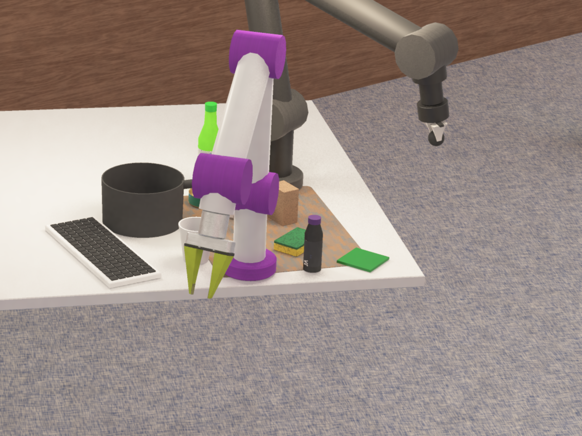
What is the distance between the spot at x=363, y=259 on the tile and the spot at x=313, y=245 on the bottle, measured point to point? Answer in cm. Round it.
15

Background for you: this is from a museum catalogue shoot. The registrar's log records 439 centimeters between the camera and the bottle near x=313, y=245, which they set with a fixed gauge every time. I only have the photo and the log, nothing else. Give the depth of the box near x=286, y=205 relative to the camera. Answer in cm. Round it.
464

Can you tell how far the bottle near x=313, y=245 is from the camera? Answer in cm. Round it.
439

